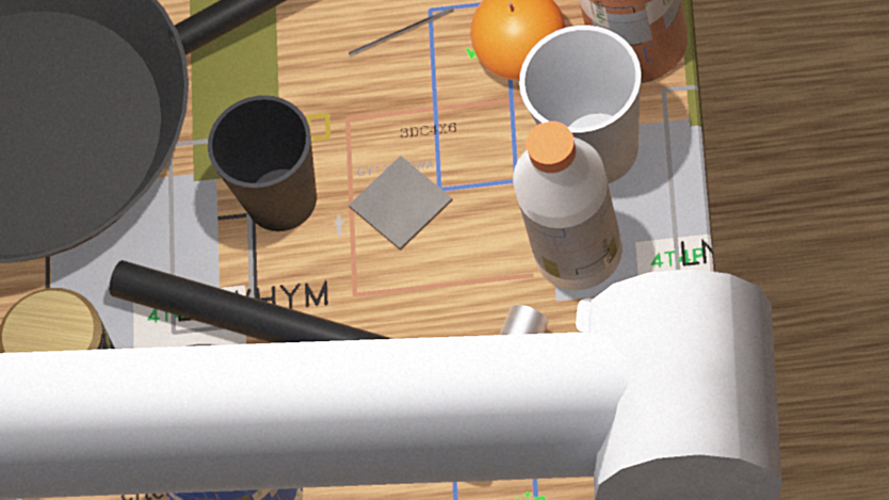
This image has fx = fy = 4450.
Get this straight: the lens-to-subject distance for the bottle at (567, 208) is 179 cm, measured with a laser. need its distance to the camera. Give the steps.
Distance ≈ 179.0 cm, as given
No estimate is needed, so the answer is 179.0 cm.
